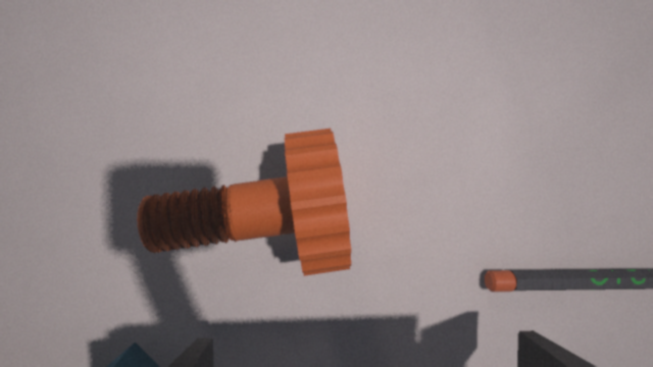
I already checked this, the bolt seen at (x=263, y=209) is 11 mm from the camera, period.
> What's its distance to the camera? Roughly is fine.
It looks closer to 11 cm, so I'd double-check that 11 mm.
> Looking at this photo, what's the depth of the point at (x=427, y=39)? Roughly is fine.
14 cm, roughly.
